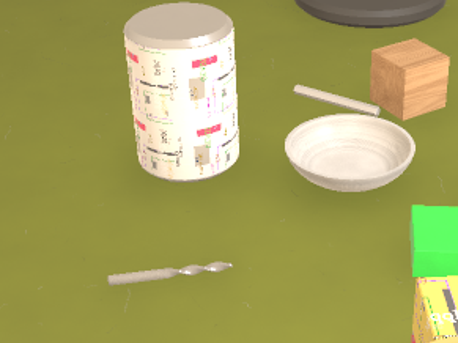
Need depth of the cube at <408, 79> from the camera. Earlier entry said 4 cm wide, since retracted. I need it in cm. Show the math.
Actual size: about 6.1 cm
Edge pixels: (370, 77), (446, 81)
Apparent size = sqrt((446 - 370)^2 + (81 - 77)^2) = 76 px
Focal length: about 910 px
Distance from the camera = focal length * actual size / apparent size = 910 * 6.1 / 76 = 73.0 cm
